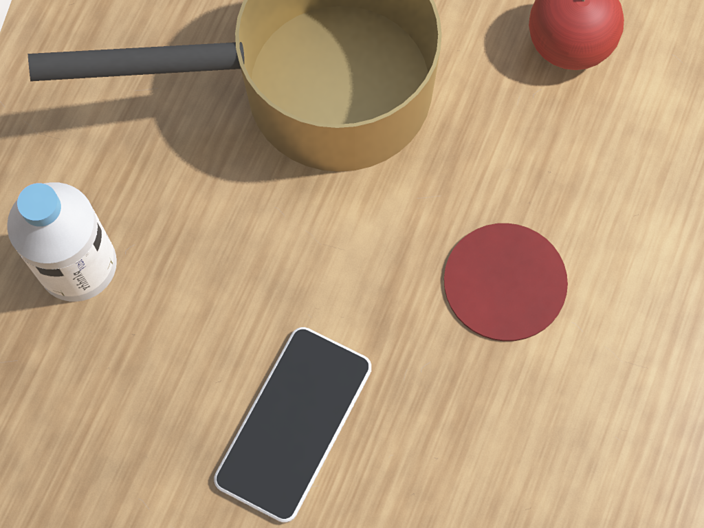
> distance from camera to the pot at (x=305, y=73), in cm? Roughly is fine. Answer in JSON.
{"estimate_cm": 114}
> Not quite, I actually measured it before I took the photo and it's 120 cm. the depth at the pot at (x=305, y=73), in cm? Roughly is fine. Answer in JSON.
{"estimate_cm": 120}
